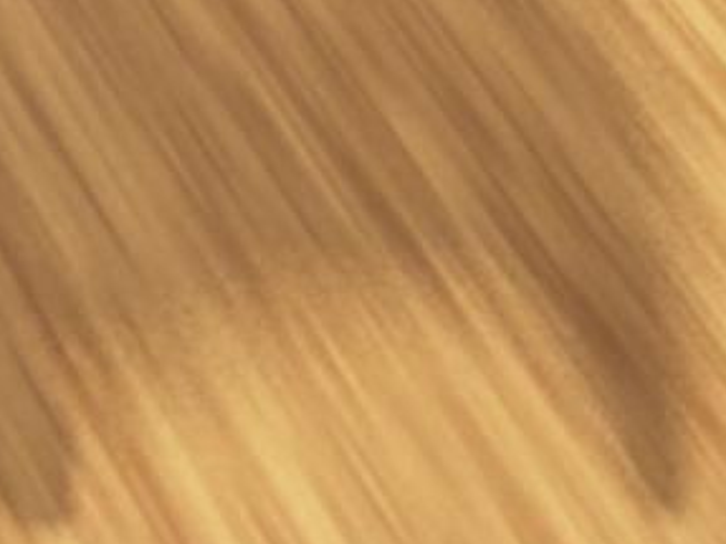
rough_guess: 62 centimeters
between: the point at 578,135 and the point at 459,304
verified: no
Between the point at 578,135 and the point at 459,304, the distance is 2.9 centimeters.
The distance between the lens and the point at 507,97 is 17.7 centimeters.
